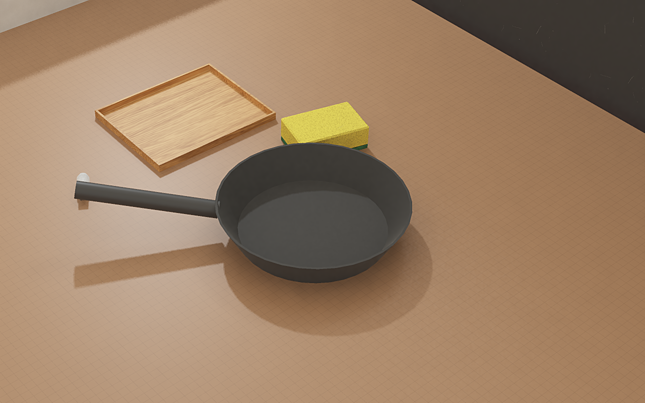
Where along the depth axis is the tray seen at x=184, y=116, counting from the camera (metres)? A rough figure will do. 1.7
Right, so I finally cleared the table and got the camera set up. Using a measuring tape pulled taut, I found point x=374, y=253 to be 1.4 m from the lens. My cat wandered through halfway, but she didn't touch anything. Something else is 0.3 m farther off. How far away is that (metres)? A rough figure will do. 1.7
